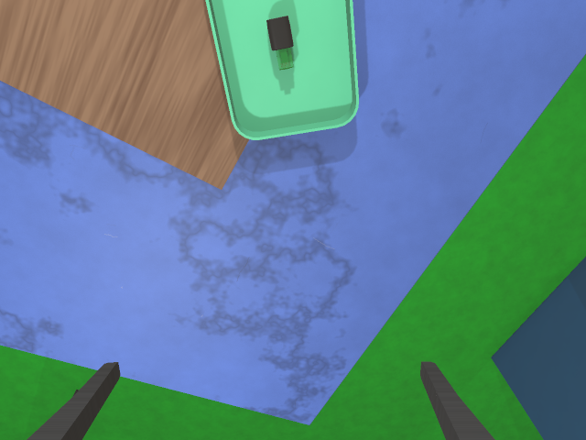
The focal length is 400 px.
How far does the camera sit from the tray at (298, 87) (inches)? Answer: 13.1 inches.
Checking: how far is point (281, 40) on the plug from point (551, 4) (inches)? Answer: 8.6 inches.
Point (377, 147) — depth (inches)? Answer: 14.4 inches.
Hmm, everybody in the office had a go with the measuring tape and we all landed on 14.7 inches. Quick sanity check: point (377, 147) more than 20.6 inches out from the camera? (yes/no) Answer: No.
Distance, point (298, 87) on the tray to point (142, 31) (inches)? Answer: 5.2 inches.
